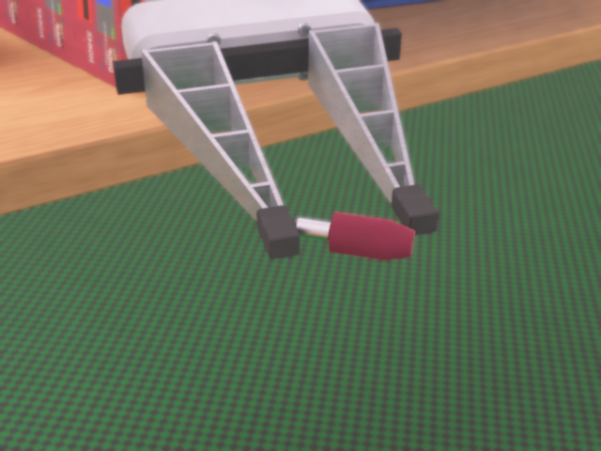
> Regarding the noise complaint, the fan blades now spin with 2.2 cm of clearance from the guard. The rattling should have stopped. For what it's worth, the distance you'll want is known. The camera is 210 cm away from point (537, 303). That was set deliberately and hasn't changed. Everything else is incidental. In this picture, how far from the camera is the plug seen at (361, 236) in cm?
27.9 cm.
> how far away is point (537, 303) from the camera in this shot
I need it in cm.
210 cm.
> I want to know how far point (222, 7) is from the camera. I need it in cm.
37.8 cm.
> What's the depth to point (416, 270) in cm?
221.2 cm.
